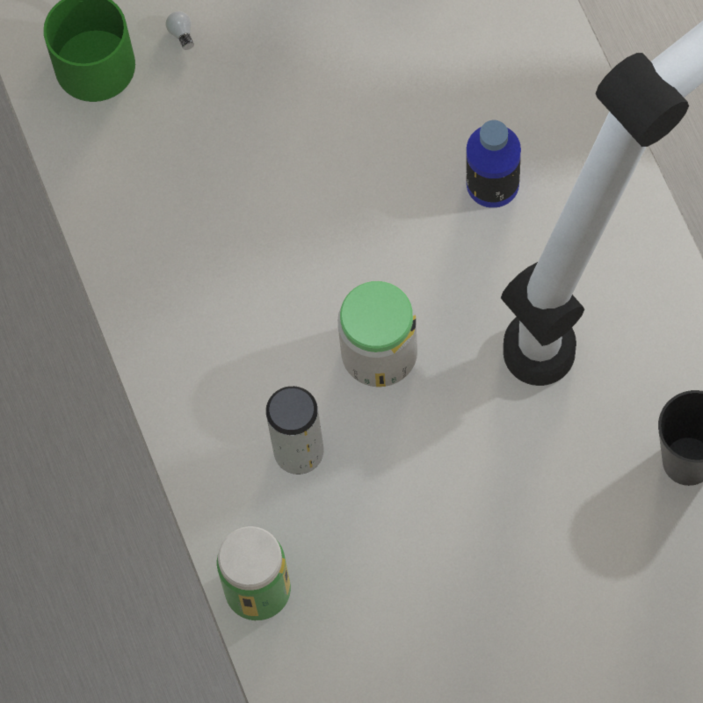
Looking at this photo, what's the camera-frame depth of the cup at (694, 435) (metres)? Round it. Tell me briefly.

2.9 m.

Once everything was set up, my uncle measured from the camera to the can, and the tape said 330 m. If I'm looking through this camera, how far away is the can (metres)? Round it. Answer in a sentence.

Roughly 2.8 m. The 330 m figure must have the wrong number or unit.

